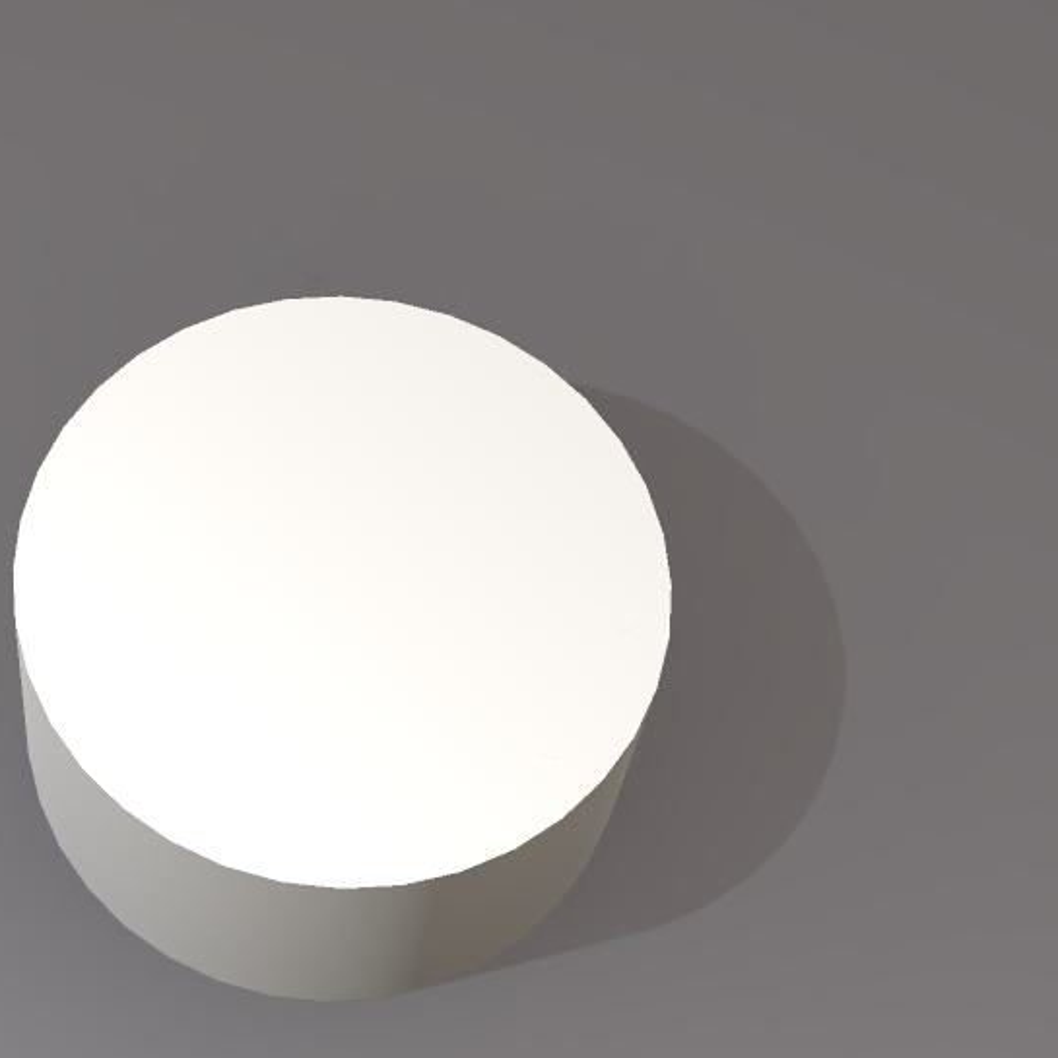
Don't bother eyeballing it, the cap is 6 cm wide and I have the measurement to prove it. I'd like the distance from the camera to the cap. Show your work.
Actual size = 6.0 cm, as given
Edges: (18, 649), (664, 649)
Apparent size = 664 - 18 = 646 px
Focal length ~ 2970 px
Depth = focal length * actual size / apparent size = 2970 * 6.0 / 646 = 27.6 cm
